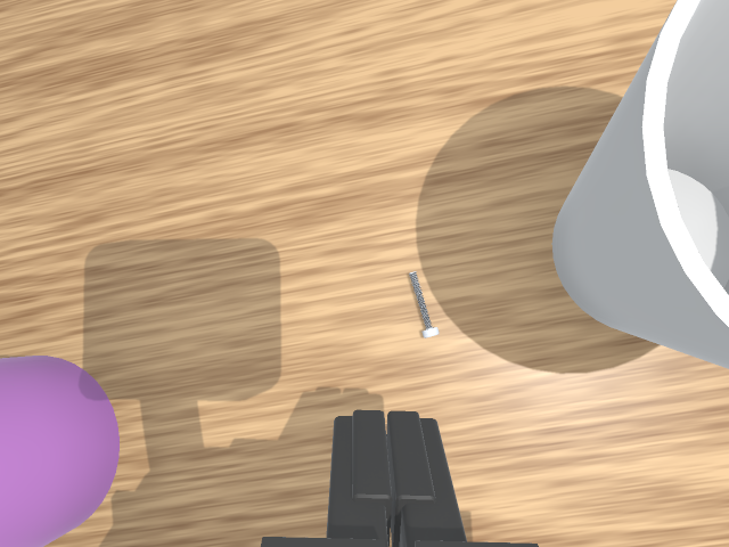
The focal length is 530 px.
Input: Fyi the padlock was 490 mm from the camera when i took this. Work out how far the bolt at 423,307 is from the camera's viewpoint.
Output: About 187 mm.
